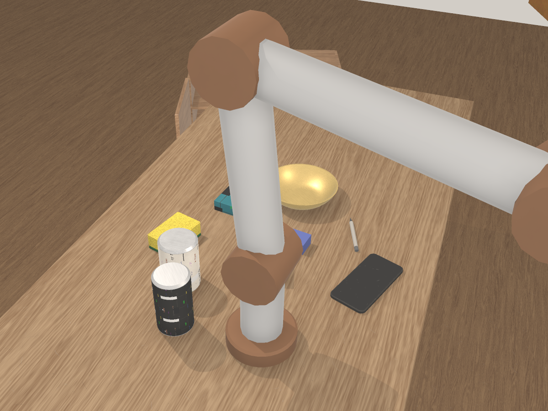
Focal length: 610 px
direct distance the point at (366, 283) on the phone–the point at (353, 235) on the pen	14.5 cm
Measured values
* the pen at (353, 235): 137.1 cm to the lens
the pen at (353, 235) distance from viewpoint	137.1 cm
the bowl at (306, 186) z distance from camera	152.7 cm
